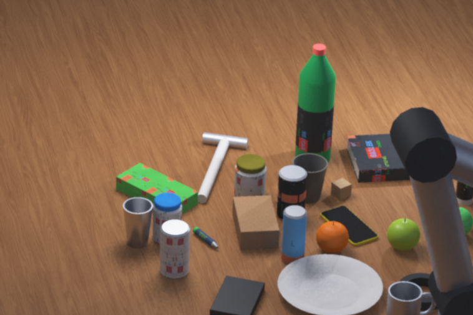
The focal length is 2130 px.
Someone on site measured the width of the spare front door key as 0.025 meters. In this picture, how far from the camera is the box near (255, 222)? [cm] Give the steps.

True span ≈ 9.8 cm
Edge pixels: (234, 223), (277, 221)
Span in the image = √((277 − 234)² + (223 − 221)²) = 43 px
Depth = focal length × true span / span in the image = 2130 × 9.8 / 43 = 485.4 cm
